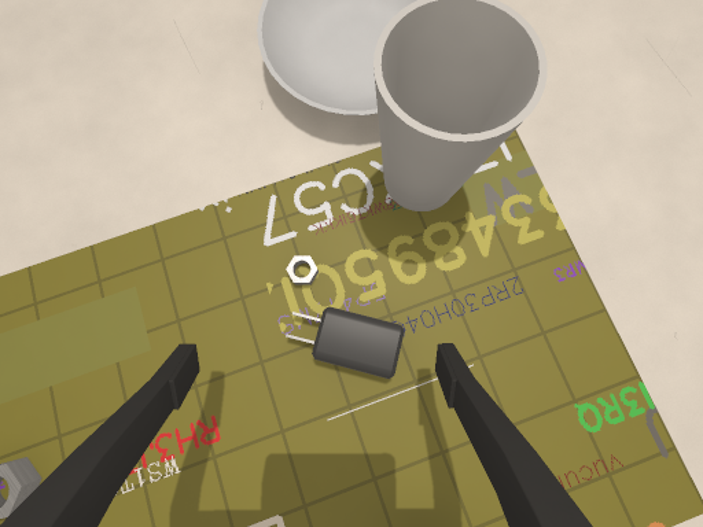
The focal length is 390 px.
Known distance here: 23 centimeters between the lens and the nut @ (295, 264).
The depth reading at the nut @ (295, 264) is 23 centimeters.
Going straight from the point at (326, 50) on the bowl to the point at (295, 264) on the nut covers 14.8 centimeters.
